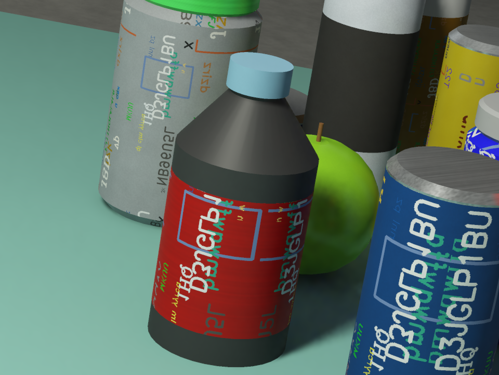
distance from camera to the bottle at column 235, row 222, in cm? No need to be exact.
Somewhere near 77 cm.
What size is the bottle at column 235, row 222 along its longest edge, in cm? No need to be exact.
I'd say 15 cm.
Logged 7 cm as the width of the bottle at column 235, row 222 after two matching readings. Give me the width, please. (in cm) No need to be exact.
Based on your figure, 7 cm.
